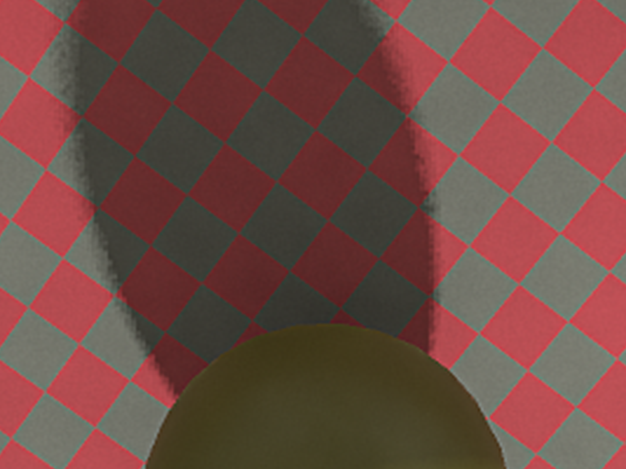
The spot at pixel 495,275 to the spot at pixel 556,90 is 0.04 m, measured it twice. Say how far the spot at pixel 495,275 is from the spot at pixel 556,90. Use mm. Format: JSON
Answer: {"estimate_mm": 40}
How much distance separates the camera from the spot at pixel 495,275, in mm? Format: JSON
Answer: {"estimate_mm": 231}
